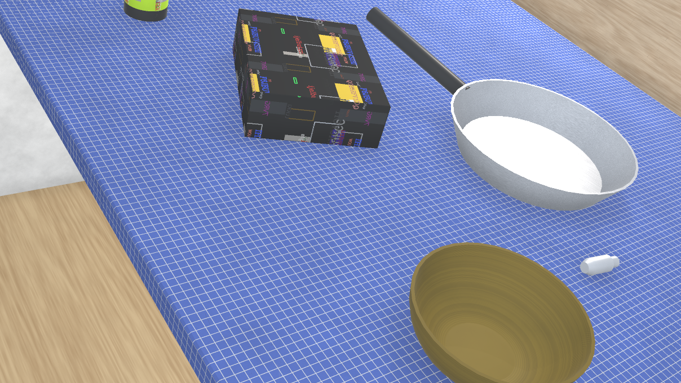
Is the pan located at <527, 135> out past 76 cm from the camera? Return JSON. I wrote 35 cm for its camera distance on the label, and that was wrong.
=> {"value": true}
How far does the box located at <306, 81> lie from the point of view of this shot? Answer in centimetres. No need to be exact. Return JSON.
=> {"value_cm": 81}
